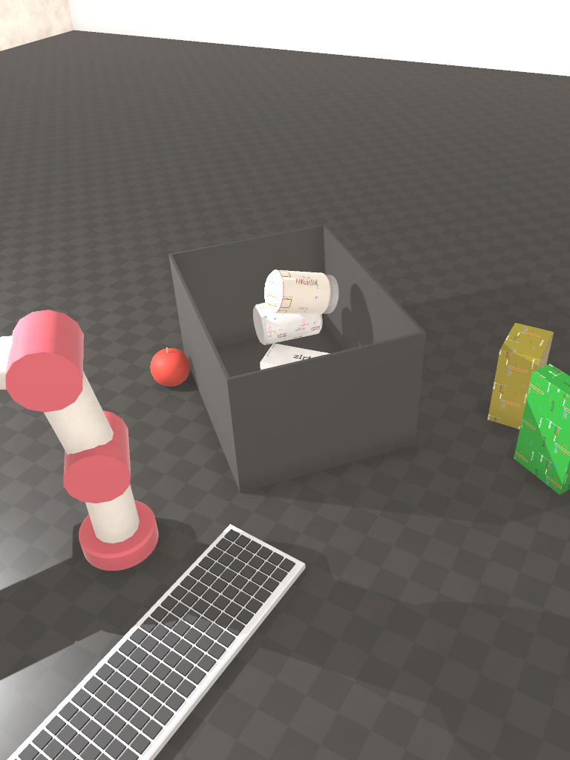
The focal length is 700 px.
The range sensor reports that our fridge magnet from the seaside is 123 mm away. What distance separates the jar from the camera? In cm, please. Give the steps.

Actual size: about 12.6 cm
Edge pixels: (264, 290), (338, 295)
Apparent size = sqrt((338 - 264)^2 + (295 - 290)^2) = 74 px
Depth = focal length * actual size / apparent size = 700 * 12.6 / 74 = 119.2 cm
